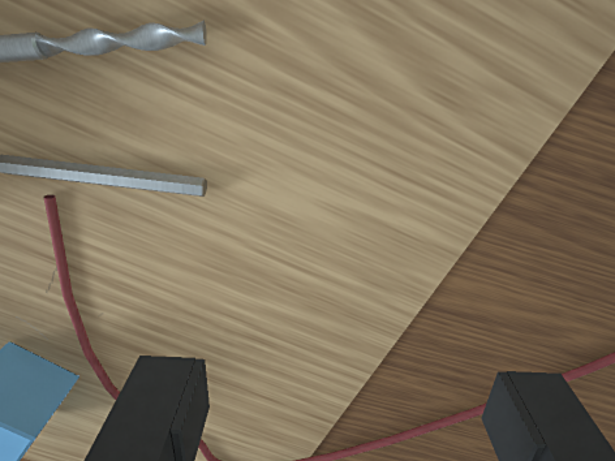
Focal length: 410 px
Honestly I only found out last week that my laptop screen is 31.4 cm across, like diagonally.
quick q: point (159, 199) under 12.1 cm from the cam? no
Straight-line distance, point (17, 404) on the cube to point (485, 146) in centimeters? 19.8 cm
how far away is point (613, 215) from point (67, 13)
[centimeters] 18.4 cm
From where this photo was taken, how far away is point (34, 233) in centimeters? 15.3 cm
